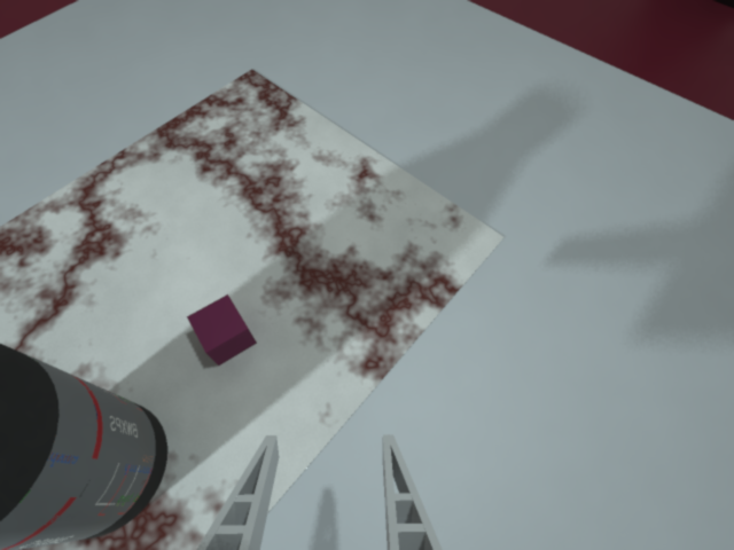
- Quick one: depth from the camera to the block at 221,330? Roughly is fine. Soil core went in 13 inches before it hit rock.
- about 8 inches
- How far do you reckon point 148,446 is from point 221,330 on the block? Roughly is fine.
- about 2 inches
